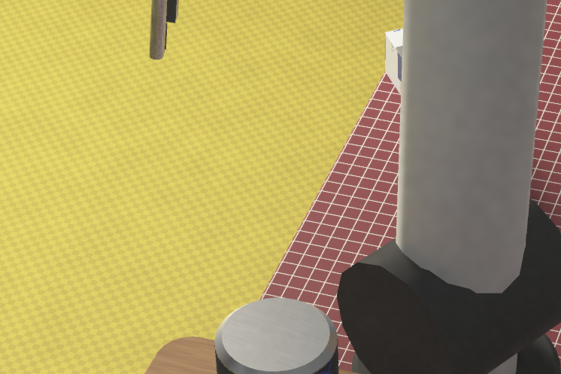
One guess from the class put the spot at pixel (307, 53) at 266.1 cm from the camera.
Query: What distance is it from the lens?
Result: Approximately 332.4 cm
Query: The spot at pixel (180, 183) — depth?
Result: Approximately 307.1 cm
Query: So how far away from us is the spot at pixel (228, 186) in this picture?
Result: Approximately 306.1 cm
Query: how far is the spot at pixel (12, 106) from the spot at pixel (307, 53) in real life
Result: Approximately 48.4 cm
